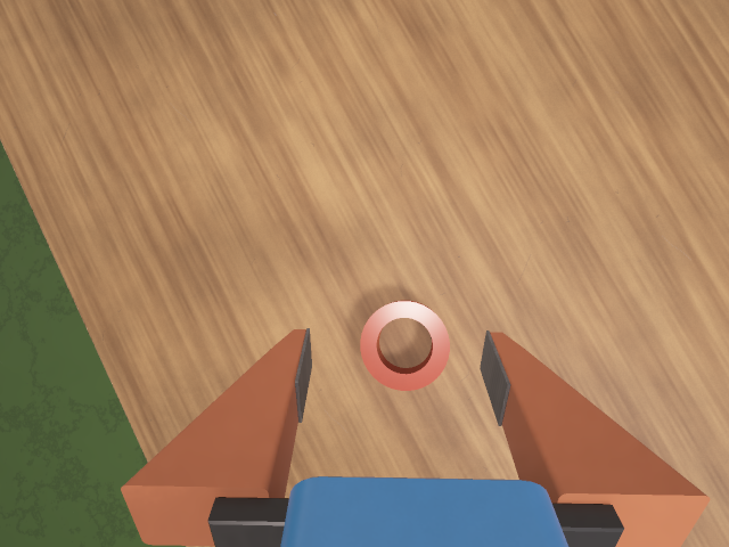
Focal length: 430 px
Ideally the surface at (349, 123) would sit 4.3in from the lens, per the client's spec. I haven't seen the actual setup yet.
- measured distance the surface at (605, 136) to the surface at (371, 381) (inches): 8
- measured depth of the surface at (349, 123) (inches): 10.7
